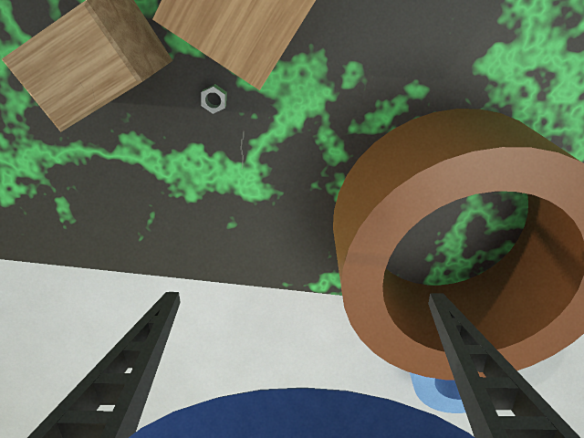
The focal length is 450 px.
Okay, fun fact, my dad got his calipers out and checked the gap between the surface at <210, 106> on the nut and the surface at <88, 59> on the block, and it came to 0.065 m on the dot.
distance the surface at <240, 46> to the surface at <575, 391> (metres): 0.331
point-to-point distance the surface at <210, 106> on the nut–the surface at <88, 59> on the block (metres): 0.065
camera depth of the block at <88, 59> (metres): 0.169
